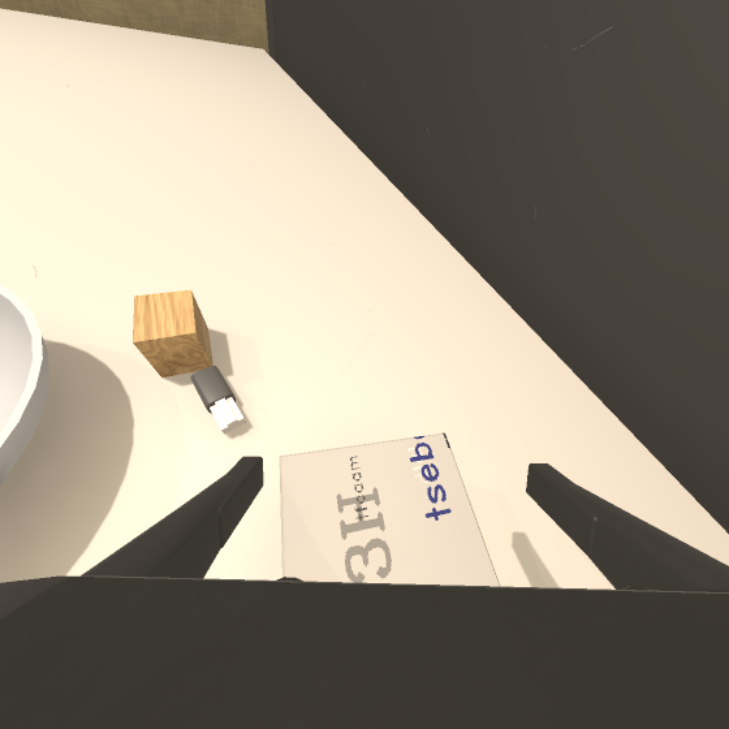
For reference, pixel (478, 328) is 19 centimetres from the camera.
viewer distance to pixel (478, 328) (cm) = 19
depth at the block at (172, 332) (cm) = 11
